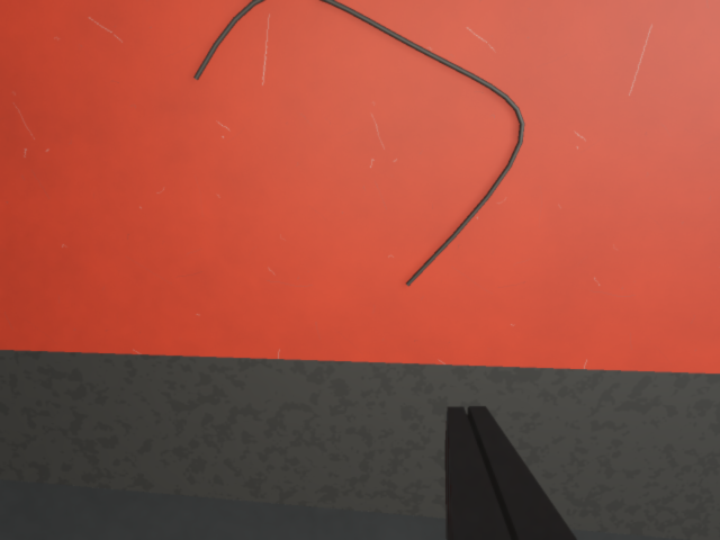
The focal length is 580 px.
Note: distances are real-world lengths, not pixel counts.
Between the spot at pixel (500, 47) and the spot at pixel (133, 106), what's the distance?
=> 21.6cm
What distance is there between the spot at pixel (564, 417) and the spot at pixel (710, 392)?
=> 10.1cm
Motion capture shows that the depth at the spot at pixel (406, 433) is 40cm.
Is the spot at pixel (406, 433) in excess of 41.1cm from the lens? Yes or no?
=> no
